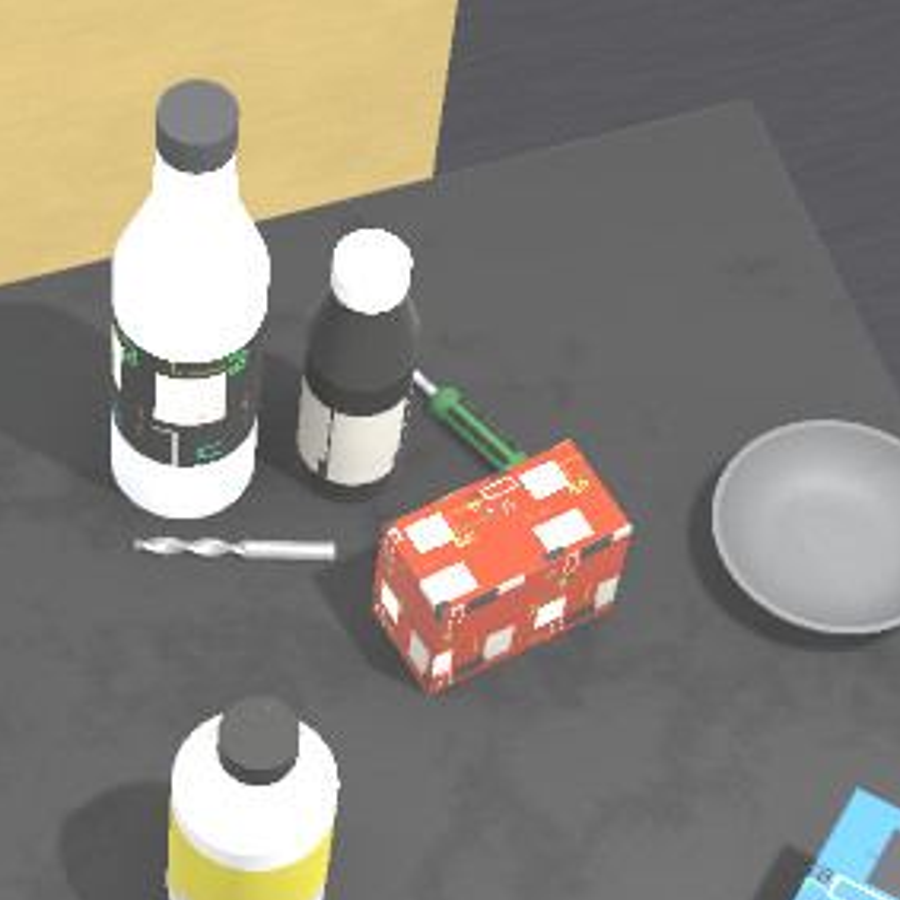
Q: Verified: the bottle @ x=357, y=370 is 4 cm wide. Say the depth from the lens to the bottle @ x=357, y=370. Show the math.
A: Physical span = 4.0 cm (from the question)
Edges: (307, 359), (411, 372)
Span in pixels = sqrt((411 - 307)^2 + (372 - 359)^2) = 105 px
Focal length: about 3440 px
Distance from the camera = focal length * physical span / span in pixels = 3440 * 4.0 / 105 = 131.0 cm
